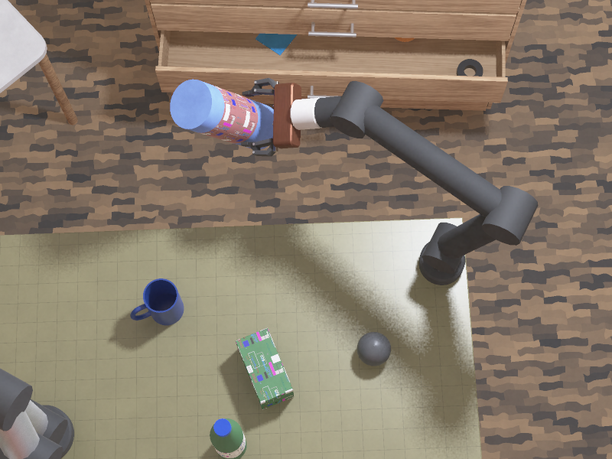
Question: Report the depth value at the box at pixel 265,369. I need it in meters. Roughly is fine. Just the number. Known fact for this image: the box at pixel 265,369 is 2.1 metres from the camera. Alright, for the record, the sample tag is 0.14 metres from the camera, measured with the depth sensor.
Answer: 2.1

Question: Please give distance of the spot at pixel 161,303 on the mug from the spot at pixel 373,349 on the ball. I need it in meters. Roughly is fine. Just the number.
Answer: 0.4

